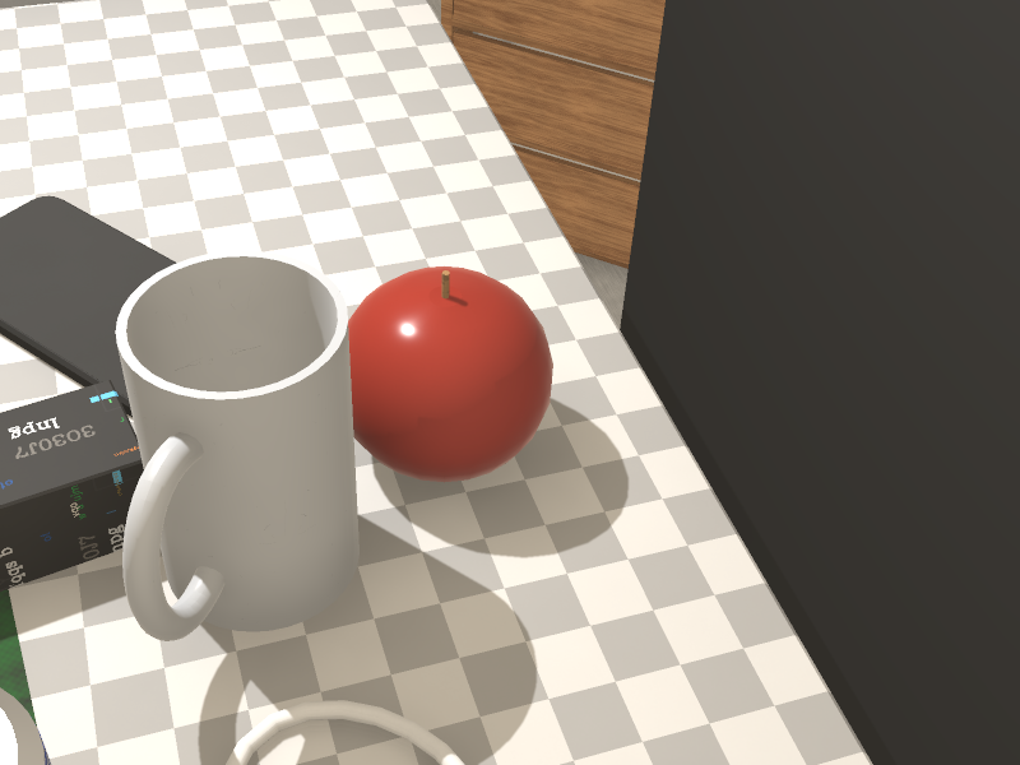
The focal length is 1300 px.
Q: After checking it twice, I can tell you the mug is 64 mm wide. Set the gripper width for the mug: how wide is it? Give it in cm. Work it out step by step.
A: Real size ~ 6.4 cm, as given
Answer: 6.4 cm
